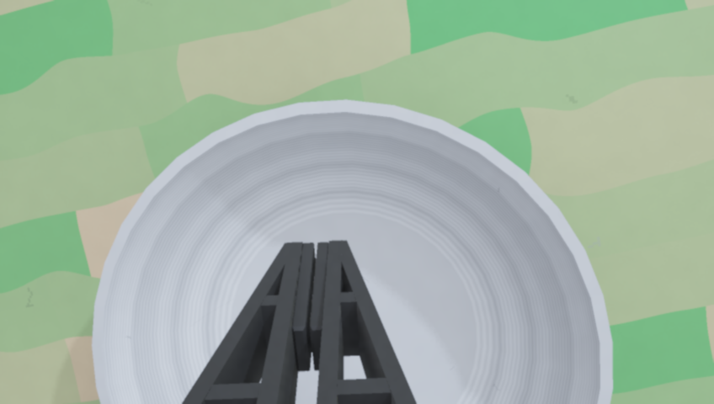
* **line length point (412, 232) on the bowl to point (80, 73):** 11.6 centimeters.
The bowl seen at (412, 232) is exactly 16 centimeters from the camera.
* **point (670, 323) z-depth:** 15.8 centimeters.
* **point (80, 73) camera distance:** 17.1 centimeters.
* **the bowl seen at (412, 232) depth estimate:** 16 centimeters.
